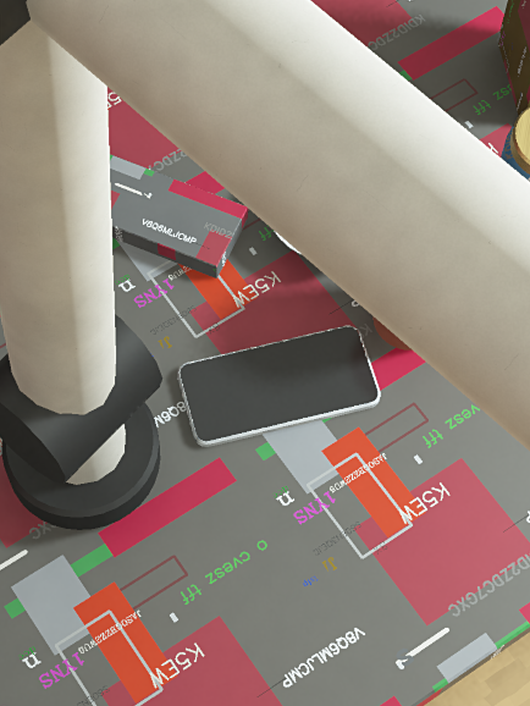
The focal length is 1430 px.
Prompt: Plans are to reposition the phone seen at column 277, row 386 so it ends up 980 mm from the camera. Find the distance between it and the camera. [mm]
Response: Roughly 1137 mm

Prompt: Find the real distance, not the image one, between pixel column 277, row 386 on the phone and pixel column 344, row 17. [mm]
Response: Roughly 380 mm

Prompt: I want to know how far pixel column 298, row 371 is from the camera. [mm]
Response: Roughly 1143 mm

